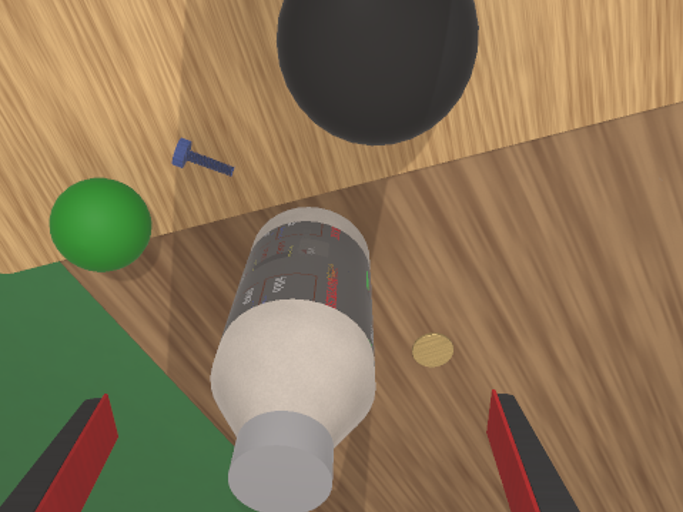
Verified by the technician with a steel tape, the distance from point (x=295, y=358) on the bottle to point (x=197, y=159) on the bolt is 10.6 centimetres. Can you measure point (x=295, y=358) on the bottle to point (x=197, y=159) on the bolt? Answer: 10.6 centimetres, going by the figure you gave.
